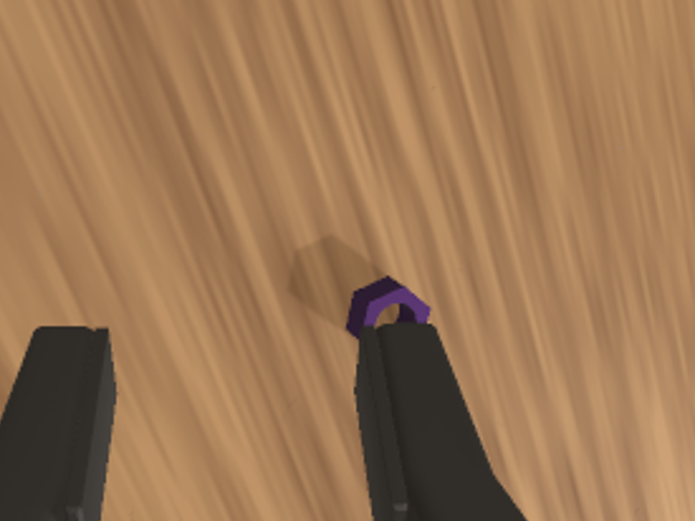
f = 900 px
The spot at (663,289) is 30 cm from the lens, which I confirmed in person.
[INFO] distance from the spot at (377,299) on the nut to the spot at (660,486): 14 cm
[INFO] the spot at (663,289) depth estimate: 30 cm
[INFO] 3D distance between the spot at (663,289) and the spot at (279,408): 13 cm
